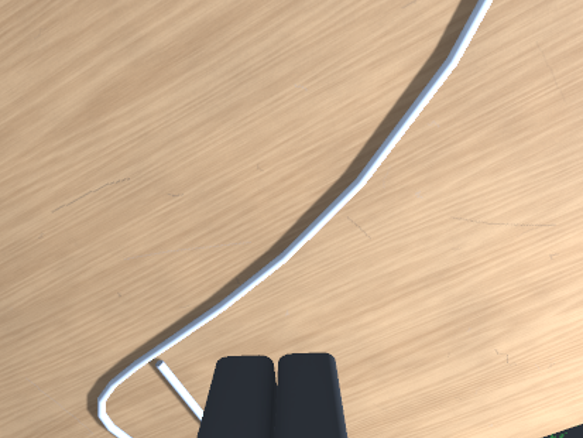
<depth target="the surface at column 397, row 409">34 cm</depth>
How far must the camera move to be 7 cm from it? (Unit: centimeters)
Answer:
27 cm
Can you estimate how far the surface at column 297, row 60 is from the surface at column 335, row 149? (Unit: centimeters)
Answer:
3.9 cm
